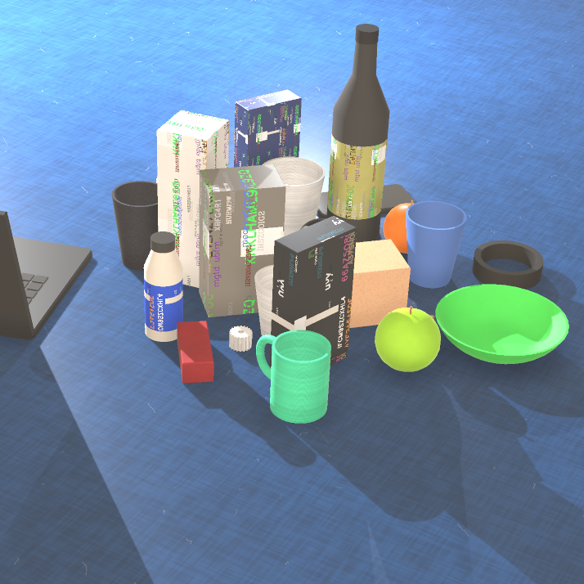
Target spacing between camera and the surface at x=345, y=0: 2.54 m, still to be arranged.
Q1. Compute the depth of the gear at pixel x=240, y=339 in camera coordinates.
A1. About 1.69 m.

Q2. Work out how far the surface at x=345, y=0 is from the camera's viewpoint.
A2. Approximately 2.78 m.

